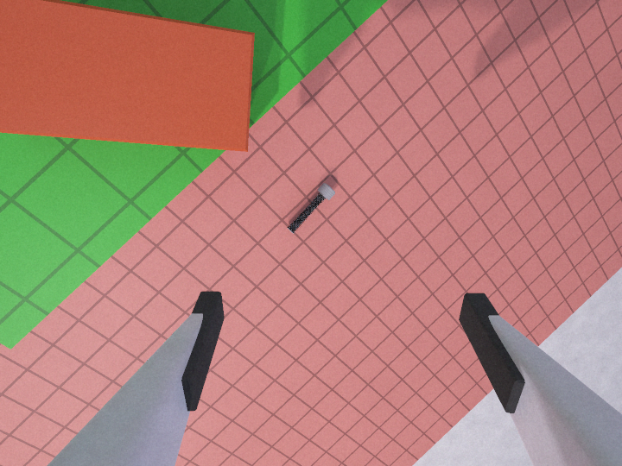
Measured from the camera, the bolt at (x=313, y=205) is 22.8 cm away.
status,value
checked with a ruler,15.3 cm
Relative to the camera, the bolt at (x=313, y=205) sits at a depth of 15.3 cm.
